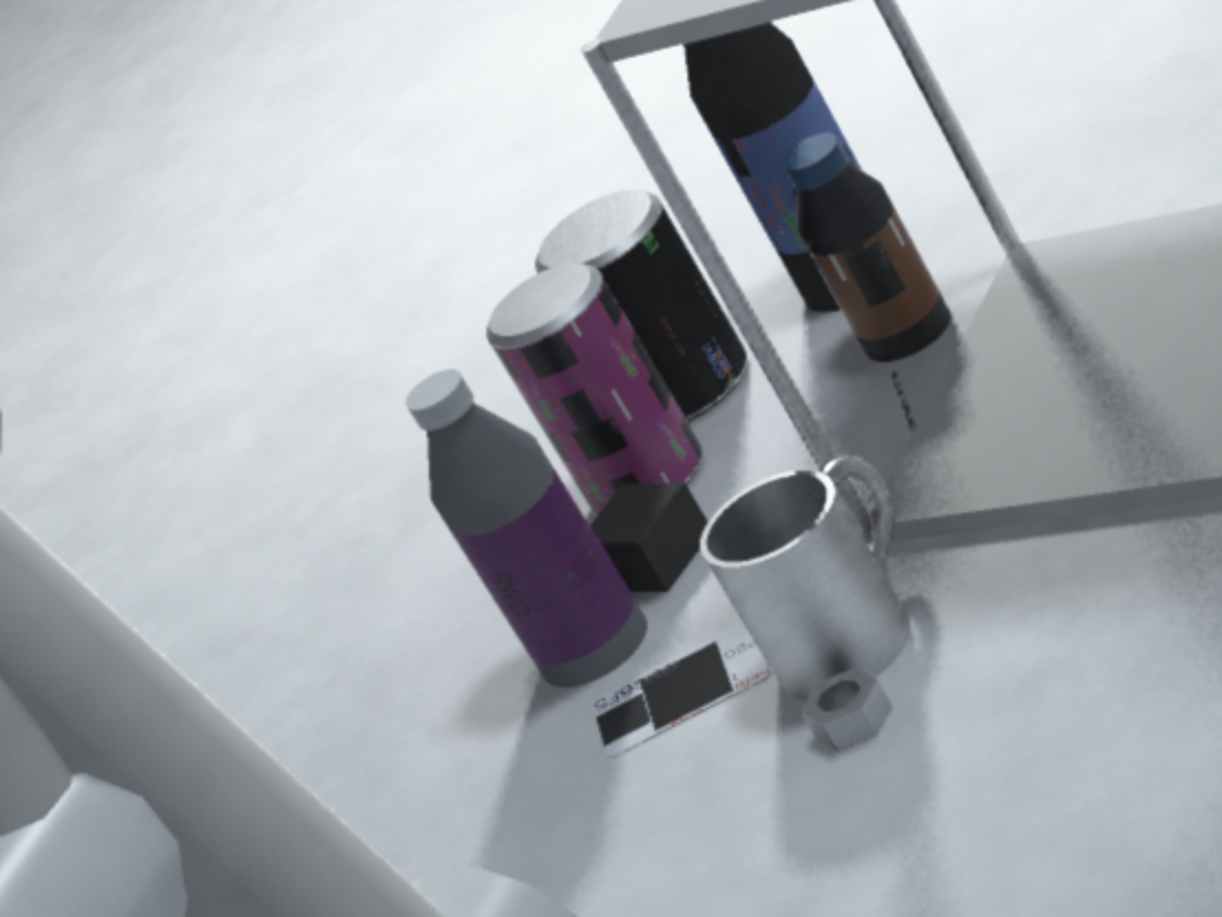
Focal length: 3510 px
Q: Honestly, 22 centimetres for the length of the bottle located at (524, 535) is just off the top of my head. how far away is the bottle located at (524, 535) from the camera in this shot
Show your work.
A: True size ≈ 17.3 cm
Opposite edges: (426, 378), (608, 670)
Size in the image = √((608 - 426)² + (670 - 378)²) = 344 px
Depth = focal length × true size / size in the image = 3510 × 17.3 / 344 = 176.5 cm
